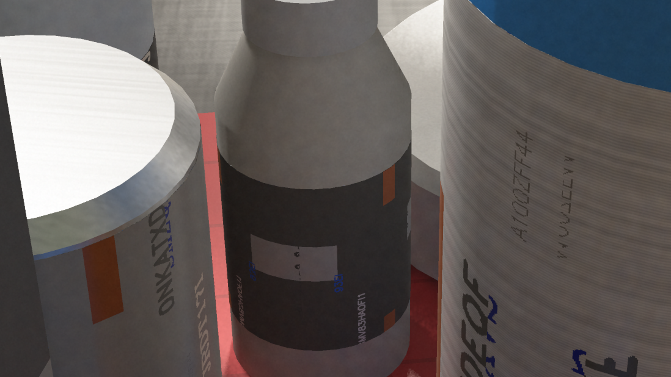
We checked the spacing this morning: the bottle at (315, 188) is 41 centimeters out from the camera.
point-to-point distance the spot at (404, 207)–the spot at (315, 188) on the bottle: 3.3 centimeters
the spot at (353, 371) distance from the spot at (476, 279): 16 centimeters
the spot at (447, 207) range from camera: 30.1 centimeters
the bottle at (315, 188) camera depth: 41 centimeters
